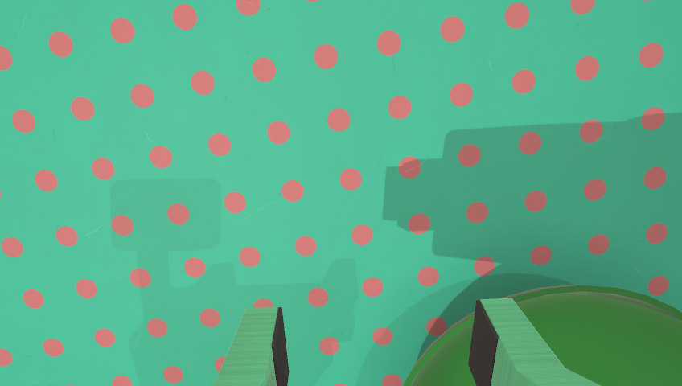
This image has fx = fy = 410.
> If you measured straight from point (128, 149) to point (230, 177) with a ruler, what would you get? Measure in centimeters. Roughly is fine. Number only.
5
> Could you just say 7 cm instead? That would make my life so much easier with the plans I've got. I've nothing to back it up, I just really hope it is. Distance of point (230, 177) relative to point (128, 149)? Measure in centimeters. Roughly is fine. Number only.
5
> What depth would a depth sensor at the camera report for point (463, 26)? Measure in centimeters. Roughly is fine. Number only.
20
